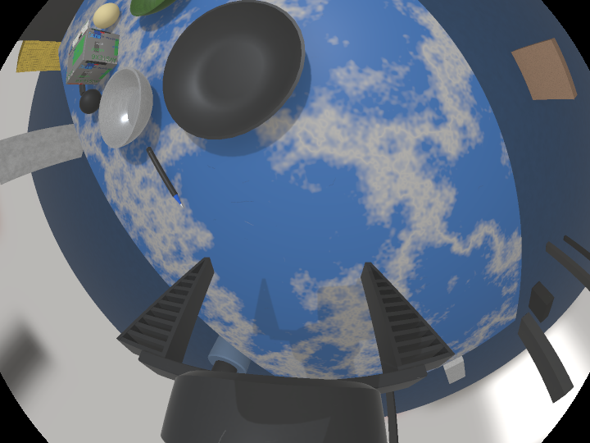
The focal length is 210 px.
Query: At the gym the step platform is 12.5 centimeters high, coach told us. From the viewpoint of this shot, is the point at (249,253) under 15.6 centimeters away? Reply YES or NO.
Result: NO
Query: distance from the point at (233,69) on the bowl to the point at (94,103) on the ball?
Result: roughly 25.2 centimeters
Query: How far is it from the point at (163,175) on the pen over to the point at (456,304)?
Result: roughly 44.6 centimeters
